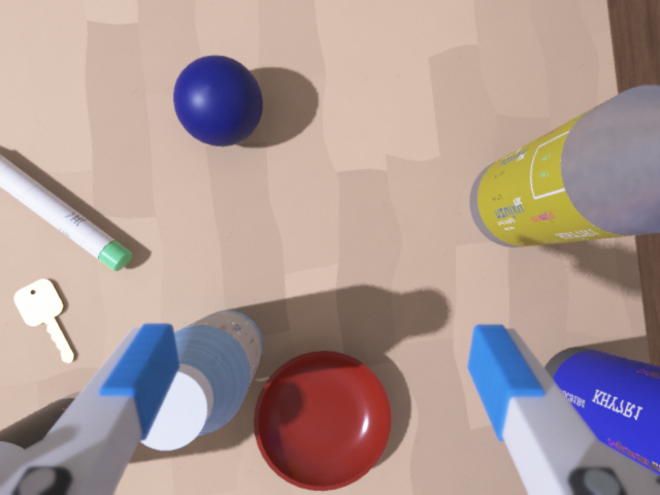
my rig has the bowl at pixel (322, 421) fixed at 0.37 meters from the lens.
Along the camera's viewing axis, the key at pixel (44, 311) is 0.36 meters out.
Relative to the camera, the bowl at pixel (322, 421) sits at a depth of 0.37 meters.
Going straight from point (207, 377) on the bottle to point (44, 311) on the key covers 0.214 meters.
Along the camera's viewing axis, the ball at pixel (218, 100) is 0.316 meters out.
